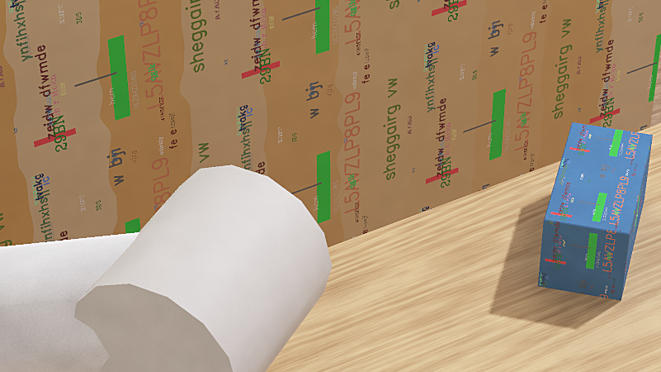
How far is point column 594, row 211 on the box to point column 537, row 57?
Around 22.3 in
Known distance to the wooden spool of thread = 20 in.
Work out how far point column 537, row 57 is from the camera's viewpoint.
Around 81.3 in
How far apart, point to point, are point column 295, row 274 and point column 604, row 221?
Around 21.2 in
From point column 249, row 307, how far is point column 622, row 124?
Around 50.1 in
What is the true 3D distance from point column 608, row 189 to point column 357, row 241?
Around 8.5 in
